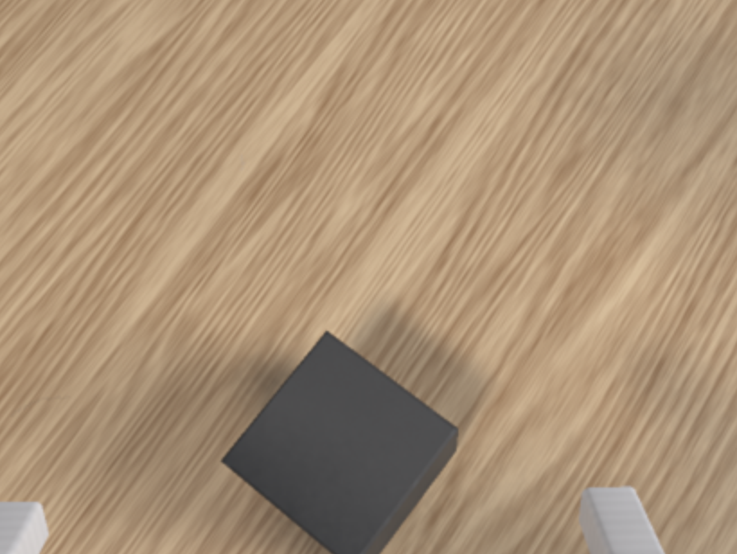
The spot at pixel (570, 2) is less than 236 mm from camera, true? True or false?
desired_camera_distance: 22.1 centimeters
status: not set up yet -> false
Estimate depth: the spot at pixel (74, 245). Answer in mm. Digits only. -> 269
